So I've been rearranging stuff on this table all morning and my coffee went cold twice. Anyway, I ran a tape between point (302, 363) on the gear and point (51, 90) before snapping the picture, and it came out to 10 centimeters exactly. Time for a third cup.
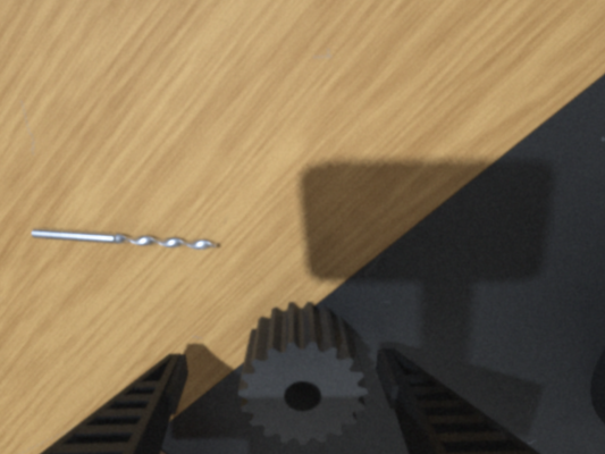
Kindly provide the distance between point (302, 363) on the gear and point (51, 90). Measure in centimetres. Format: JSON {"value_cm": 10}
